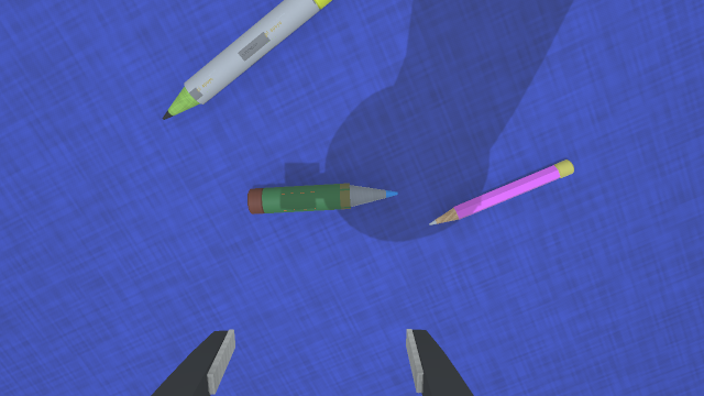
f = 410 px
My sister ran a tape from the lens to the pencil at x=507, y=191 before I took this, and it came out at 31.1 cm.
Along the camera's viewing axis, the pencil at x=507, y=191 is 31.1 cm out.
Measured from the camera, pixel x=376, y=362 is 36.2 cm away.
